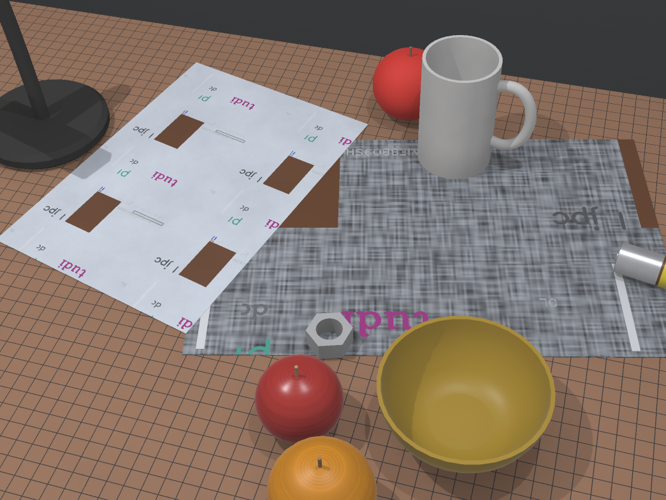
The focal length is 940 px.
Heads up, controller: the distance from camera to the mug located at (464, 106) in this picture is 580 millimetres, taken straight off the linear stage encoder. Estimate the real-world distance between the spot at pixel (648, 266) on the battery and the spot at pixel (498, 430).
141 millimetres.
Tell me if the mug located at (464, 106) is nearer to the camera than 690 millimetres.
Yes.
